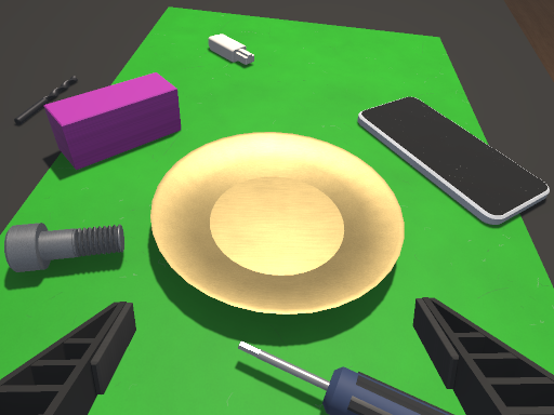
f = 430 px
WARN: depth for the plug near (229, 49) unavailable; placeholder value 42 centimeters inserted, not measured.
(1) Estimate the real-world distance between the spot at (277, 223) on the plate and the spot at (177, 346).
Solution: About 9.4 centimeters.
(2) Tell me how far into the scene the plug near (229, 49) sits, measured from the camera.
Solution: About 40.8 centimeters.
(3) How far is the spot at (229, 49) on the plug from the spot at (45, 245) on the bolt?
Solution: About 26.6 centimeters.
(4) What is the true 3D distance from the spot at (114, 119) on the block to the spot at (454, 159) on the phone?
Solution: About 24.5 centimeters.
